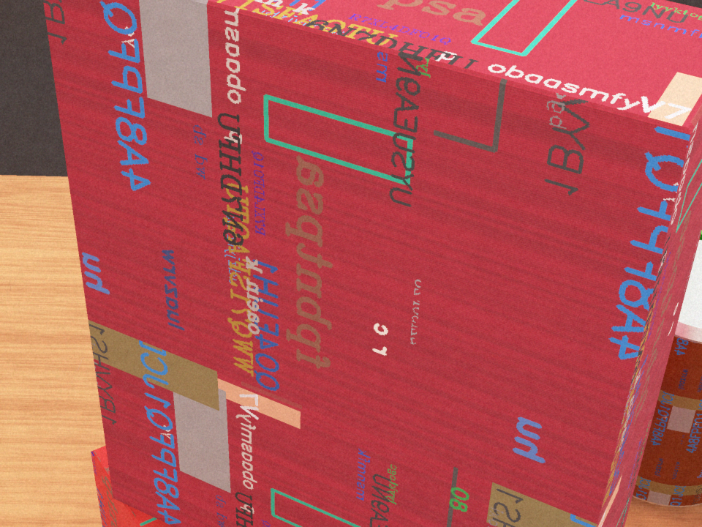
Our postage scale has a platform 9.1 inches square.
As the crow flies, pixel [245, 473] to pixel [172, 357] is 1.8 inches.
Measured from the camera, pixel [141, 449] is 15.6 inches away.
